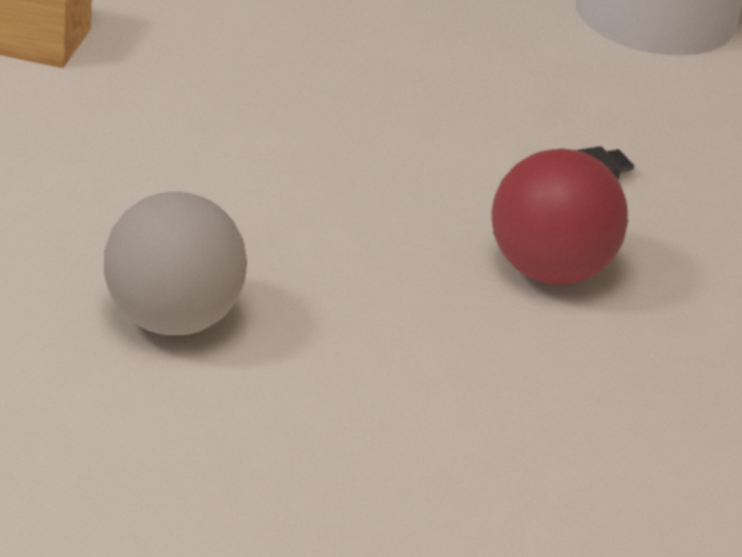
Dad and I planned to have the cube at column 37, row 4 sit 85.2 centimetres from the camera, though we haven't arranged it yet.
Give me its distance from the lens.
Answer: Depth: 96.2 centimetres.
